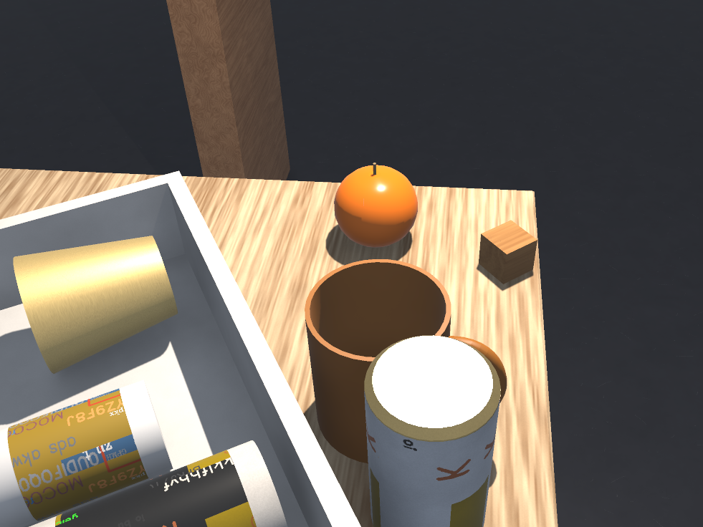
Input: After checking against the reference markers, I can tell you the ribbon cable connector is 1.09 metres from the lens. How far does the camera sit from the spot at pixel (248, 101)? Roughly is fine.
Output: 1.8 metres
